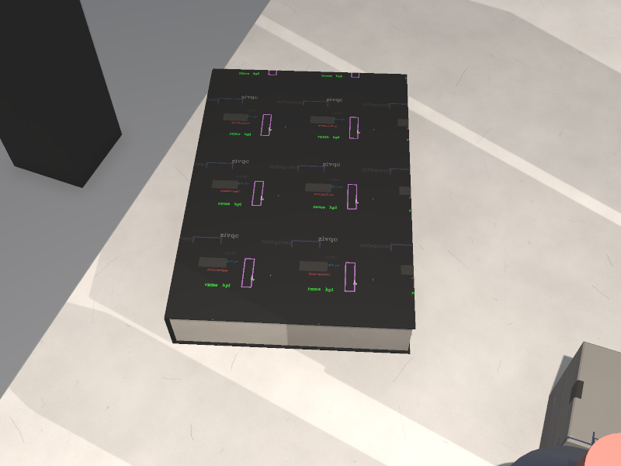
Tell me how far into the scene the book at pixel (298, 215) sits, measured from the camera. ~515 mm.
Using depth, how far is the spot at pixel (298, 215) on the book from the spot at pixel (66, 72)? ~1030 mm.
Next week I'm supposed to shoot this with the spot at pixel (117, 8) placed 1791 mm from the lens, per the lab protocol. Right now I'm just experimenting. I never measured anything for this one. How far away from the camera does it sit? ~1928 mm.
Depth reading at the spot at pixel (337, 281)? ~483 mm.
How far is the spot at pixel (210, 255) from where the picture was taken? ~496 mm.
